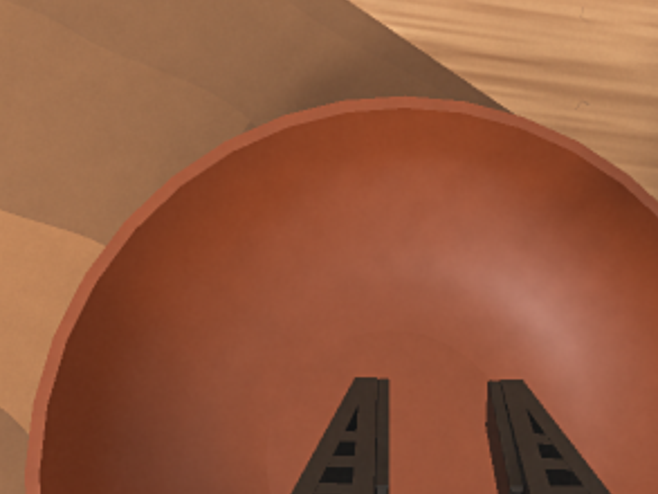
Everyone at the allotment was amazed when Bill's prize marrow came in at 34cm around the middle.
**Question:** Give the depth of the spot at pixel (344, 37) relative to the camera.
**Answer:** Depth: 29.5cm.

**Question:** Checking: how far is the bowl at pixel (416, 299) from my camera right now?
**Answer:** It's 27.5cm away.

